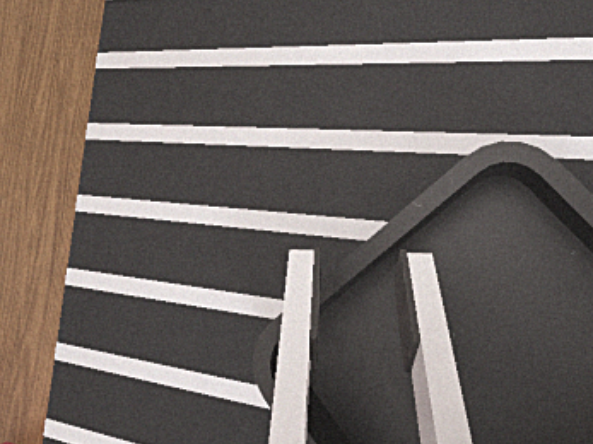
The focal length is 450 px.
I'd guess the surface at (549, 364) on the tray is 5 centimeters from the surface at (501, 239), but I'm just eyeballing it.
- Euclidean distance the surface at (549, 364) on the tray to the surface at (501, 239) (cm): 4
